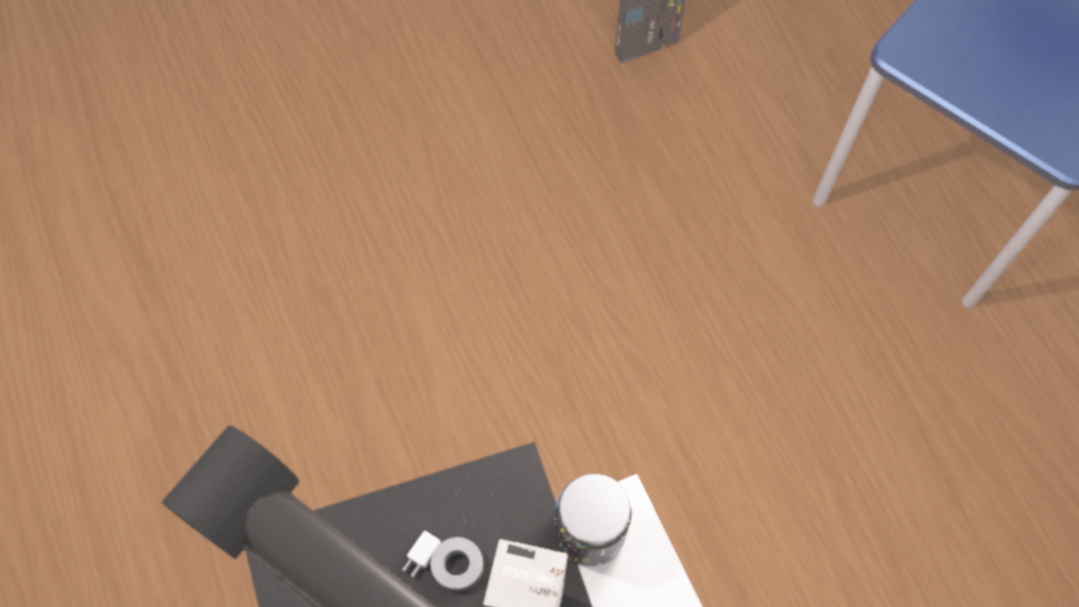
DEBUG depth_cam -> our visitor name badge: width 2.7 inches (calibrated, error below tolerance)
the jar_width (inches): 3.4
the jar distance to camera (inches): 47
